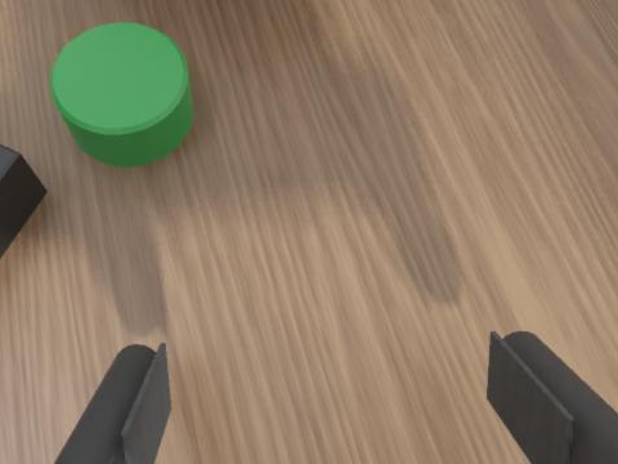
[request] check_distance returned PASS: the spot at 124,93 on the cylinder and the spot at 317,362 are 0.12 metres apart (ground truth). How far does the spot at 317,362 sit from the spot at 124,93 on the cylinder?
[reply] The straight-line distance between the spot at 124,93 on the cylinder and the spot at 317,362 is 0.12 metres.
